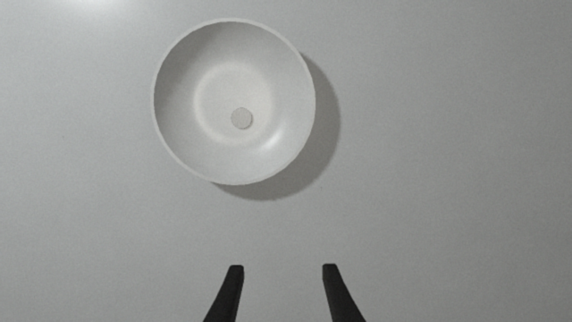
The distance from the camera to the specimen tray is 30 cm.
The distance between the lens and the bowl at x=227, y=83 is 30 cm.
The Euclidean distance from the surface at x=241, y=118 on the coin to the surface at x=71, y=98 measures 15.7 cm.
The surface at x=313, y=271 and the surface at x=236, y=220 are 9.4 cm apart.
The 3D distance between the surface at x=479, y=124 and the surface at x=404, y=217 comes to 11.4 cm.
